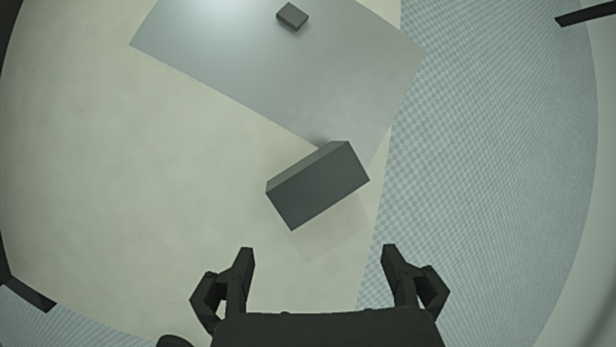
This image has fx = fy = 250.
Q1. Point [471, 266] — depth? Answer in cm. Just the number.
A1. 152.8

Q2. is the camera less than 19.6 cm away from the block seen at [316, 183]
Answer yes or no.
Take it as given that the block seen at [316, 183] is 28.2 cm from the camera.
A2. no

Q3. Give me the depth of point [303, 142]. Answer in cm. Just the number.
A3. 35.7

